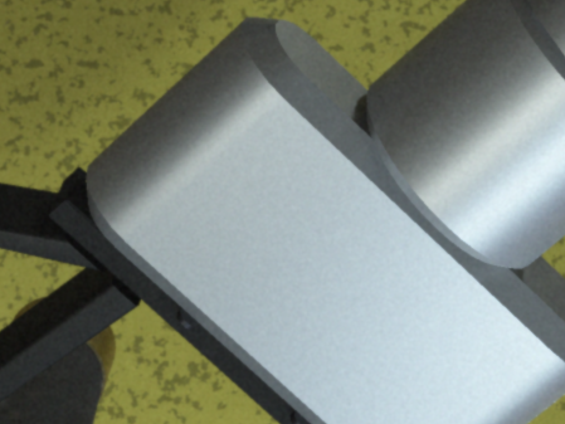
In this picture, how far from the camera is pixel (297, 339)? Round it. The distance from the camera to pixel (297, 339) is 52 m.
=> That 52 m doesn't fit this picture. I'd estimate 52 centimeters.
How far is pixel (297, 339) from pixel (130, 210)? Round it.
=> 4 centimeters.
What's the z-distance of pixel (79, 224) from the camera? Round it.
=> 52 centimeters.
